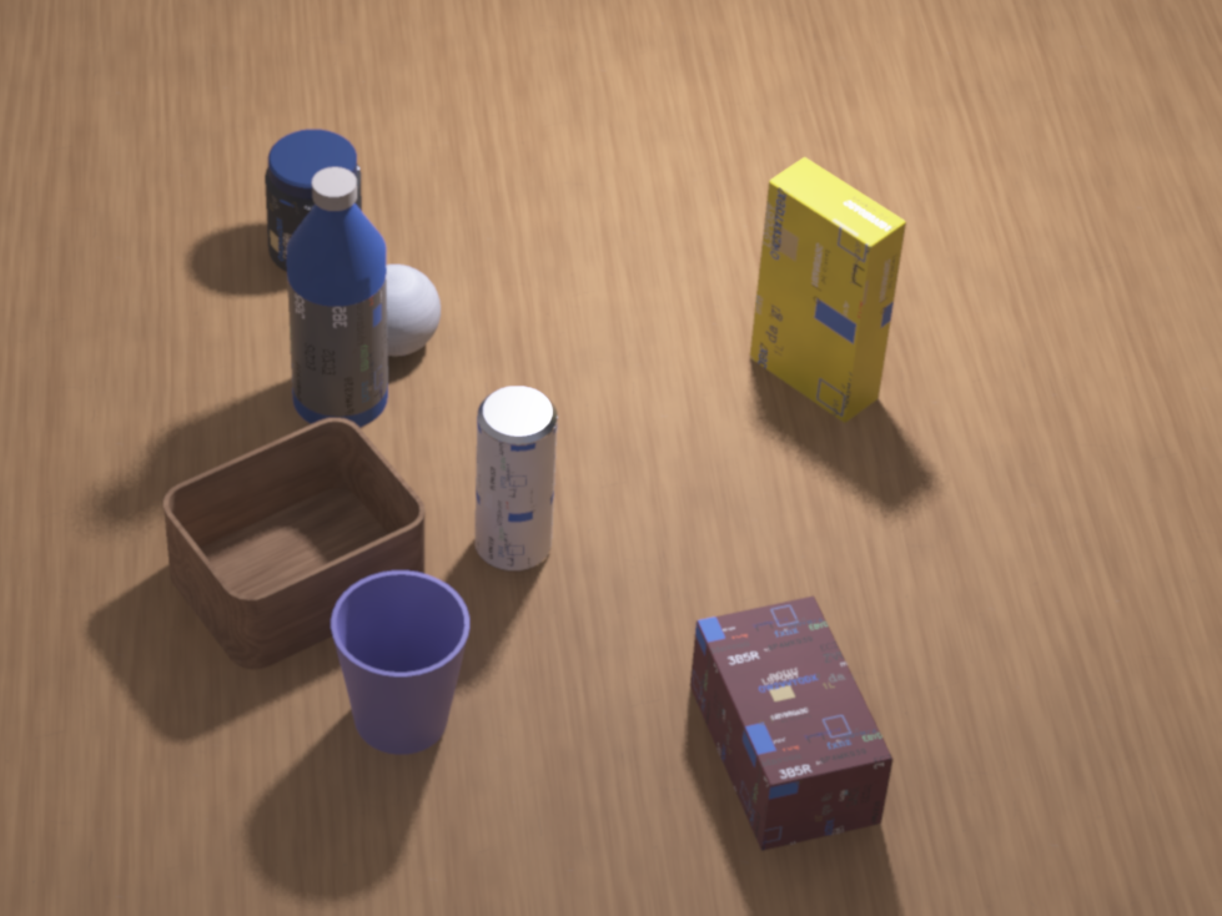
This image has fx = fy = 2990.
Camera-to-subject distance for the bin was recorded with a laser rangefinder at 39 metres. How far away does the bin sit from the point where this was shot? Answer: That 39 metres doesn't fit this picture. I'd estimate 2.07 metres.
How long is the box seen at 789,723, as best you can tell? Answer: 0.15 metres.
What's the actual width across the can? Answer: 0.05 metres.
